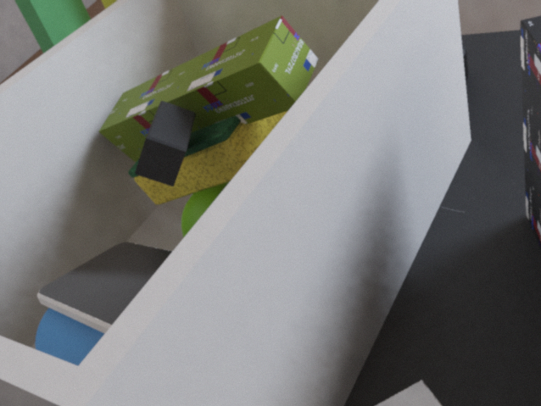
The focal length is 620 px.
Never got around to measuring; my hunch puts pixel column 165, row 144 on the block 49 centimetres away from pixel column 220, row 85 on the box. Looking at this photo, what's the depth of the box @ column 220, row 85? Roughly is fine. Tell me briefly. Roughly 39 centimetres from the viewpoint.
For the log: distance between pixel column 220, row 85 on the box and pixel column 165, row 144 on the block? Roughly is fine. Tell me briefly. roughly 6 centimetres
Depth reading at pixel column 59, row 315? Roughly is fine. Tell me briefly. Depth: 38 centimetres.
